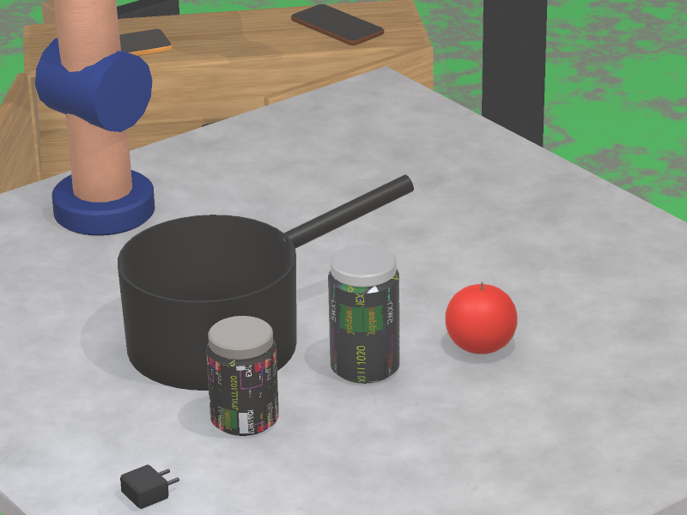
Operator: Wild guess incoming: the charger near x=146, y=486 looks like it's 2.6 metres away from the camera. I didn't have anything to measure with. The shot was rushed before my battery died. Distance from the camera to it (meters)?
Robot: 2.17 metres.
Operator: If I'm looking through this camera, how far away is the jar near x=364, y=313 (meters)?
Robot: 2.32 metres.
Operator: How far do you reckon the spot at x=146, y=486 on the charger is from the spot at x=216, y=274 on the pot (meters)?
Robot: 0.41 metres.
